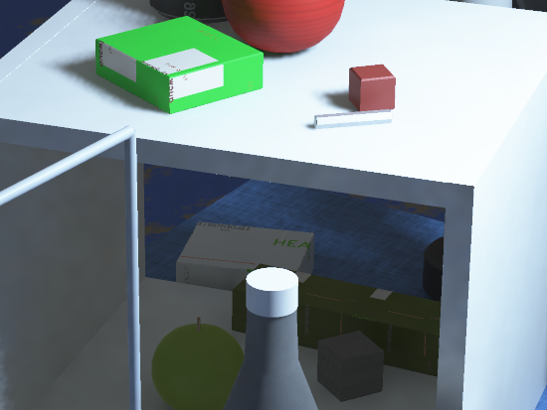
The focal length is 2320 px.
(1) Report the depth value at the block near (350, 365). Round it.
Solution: about 1.6 meters
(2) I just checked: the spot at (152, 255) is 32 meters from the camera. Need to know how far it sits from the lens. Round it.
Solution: That 32 meters doesn't fit this picture. I'd estimate 1.9 meters.
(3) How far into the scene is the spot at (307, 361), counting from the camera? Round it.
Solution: about 1.7 meters
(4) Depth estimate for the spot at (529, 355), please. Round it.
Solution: about 1.6 meters
